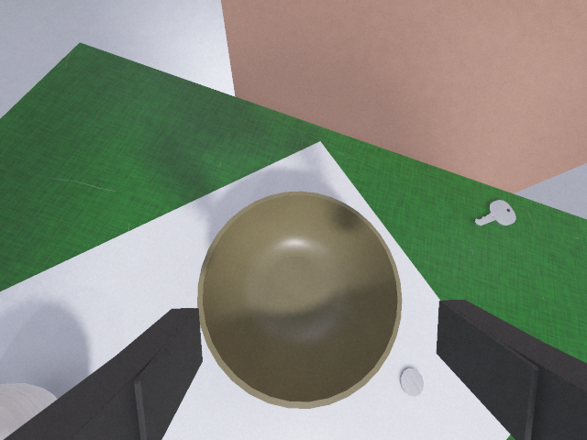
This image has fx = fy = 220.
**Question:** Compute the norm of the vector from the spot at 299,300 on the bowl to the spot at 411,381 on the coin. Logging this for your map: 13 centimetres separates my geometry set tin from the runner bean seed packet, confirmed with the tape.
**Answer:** About 10.3 centimetres.

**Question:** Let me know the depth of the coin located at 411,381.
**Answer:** About 16.9 centimetres.

